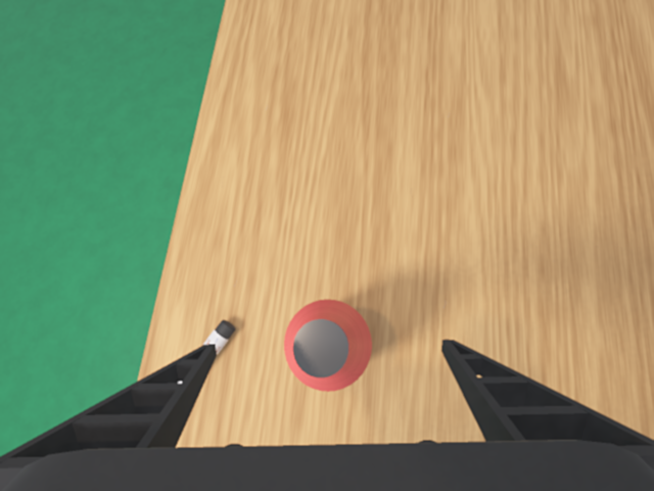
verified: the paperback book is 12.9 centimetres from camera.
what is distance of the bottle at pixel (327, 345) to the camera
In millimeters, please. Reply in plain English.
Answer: The bottle at pixel (327, 345) is at a depth of 171 mm.
